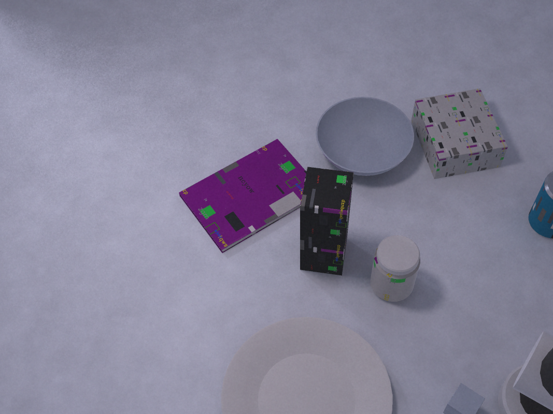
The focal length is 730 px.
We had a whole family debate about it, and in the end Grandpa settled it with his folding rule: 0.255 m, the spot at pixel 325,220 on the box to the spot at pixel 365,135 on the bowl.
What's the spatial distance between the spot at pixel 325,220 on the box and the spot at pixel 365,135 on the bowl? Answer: 0.255 m
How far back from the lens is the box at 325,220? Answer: around 0.81 m
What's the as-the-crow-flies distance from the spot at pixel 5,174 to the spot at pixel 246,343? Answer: around 0.426 m
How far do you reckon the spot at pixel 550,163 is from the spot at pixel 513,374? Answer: around 0.327 m
